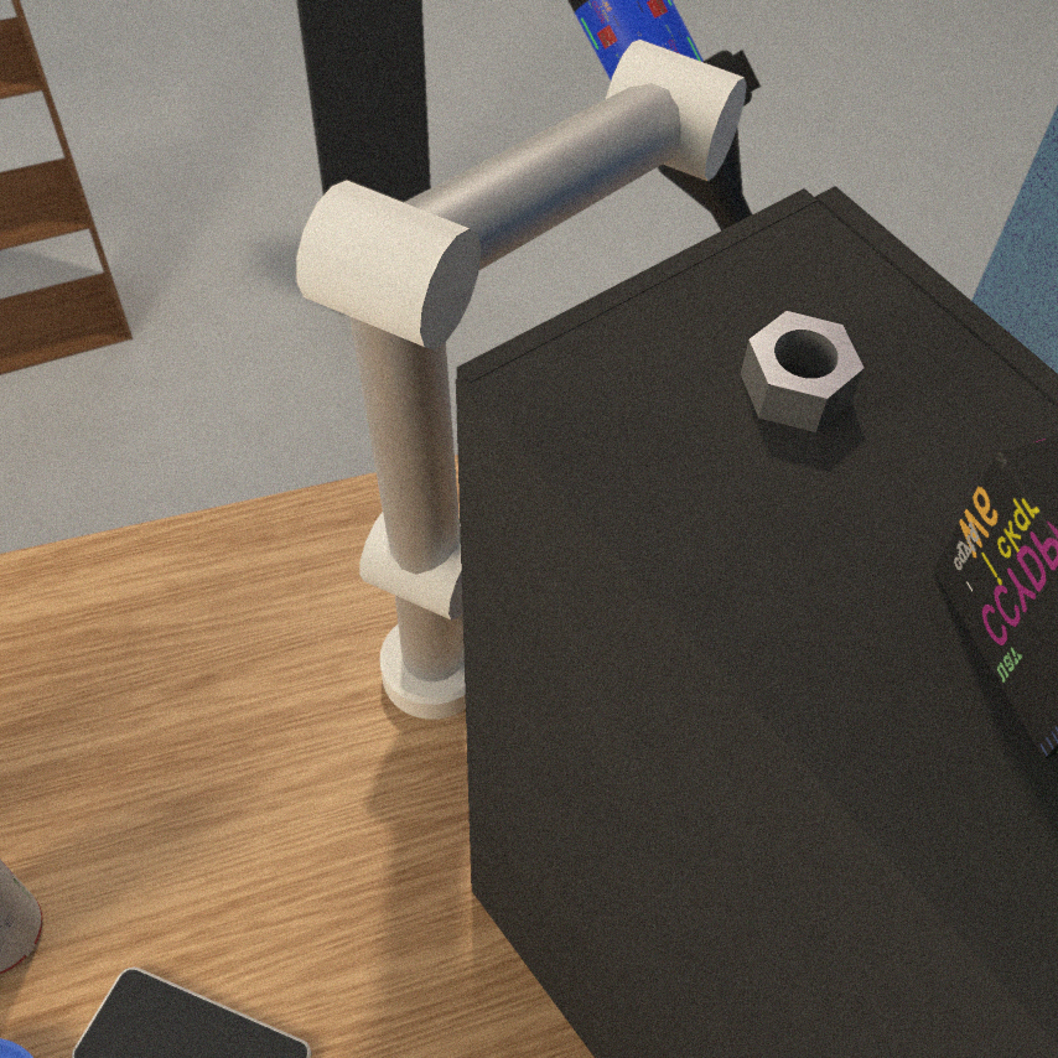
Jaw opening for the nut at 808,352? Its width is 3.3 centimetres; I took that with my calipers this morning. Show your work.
Real span = 3.3 cm (your figure)
No estimate is needed, so the answer is 3.3 cm.
